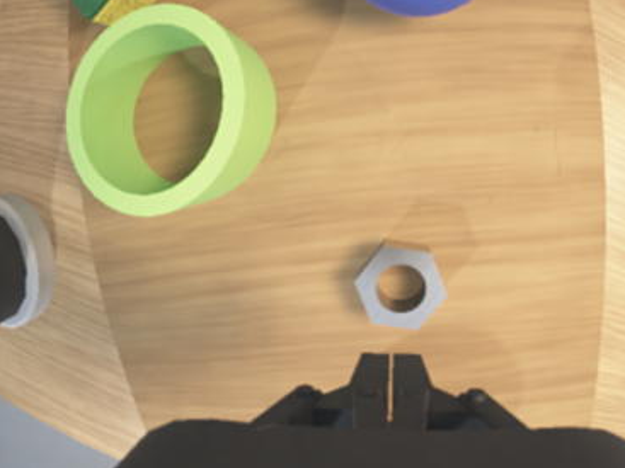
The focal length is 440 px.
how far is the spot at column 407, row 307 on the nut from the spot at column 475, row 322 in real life Close to 42 mm.
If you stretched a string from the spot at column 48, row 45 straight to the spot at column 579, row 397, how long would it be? Looks like 400 mm.
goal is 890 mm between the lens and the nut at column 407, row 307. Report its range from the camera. I'd say 209 mm.
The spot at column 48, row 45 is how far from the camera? Its depth is about 236 mm.
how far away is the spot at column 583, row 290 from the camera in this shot Roughly 203 mm from the viewpoint.
